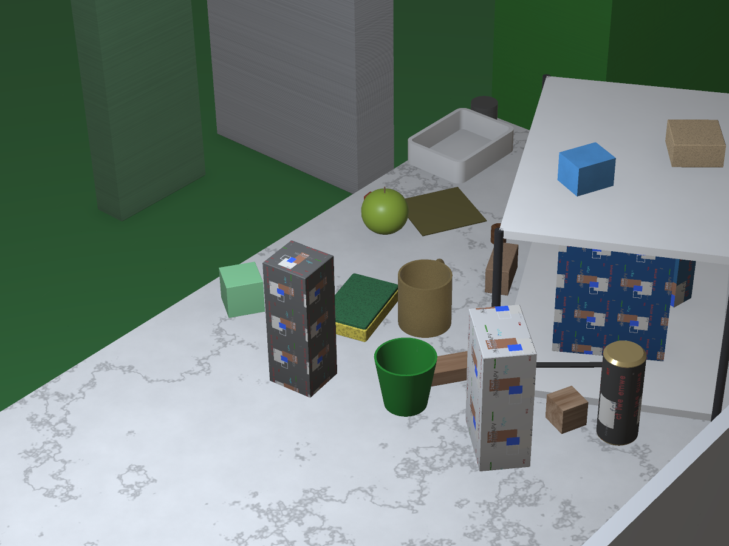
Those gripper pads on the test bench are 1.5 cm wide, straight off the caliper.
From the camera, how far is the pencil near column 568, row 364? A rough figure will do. 212 cm
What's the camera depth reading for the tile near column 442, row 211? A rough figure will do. 247 cm
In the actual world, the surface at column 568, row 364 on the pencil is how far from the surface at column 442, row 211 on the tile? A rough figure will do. 44 cm
